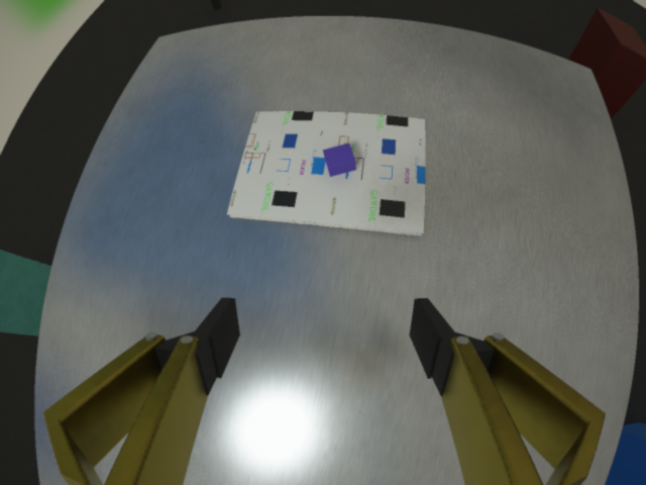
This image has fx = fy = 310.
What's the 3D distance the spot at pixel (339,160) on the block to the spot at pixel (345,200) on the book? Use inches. About 1.8 inches.
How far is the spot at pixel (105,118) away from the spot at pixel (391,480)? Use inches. ~105.2 inches
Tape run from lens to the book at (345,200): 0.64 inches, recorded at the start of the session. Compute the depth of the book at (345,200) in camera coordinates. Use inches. About 13.5 inches, going by the photo. Is 0.64 inches a typo?
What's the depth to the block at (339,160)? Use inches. It's about 13.1 inches away.
